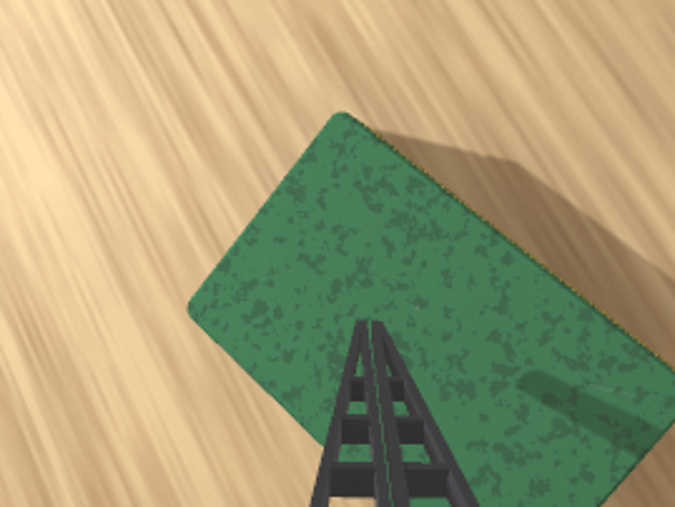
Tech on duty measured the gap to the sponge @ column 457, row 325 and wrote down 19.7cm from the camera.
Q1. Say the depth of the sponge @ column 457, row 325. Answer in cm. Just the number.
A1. 19.7

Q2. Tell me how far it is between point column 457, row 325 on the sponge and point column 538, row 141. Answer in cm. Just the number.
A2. 6.2

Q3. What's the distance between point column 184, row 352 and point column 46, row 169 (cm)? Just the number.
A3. 8.3

